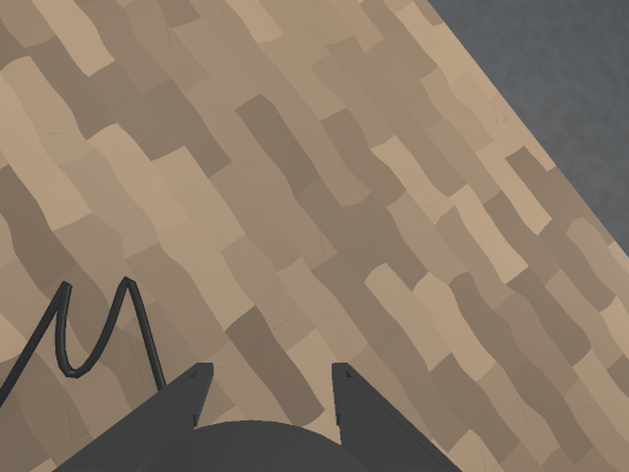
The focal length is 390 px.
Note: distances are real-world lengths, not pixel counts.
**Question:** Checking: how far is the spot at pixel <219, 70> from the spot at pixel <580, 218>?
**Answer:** ~30 centimetres

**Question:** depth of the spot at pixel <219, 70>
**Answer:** ~28 centimetres

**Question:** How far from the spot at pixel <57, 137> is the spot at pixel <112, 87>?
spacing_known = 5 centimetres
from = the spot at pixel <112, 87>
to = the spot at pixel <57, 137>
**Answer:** 5 centimetres

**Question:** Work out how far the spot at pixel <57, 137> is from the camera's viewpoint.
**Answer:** ~26 centimetres

